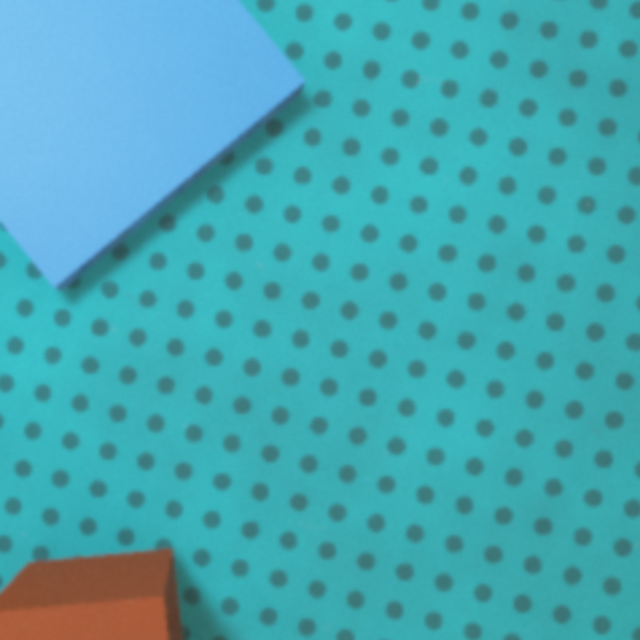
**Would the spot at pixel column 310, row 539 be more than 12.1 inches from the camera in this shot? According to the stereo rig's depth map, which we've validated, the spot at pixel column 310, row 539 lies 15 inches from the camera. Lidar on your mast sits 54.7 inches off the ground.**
Yes.

